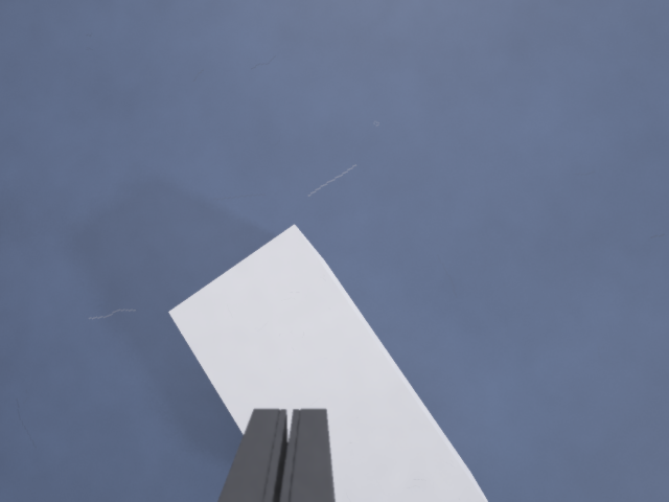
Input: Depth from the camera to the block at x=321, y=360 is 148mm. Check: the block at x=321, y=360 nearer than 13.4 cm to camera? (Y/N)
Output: N
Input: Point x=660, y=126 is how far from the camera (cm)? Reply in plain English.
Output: That's 21.2 cm.
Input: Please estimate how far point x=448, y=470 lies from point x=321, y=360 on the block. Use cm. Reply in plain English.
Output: I get 4.1 cm.
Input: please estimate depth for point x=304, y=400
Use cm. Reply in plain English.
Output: Depth: 14.7 cm.
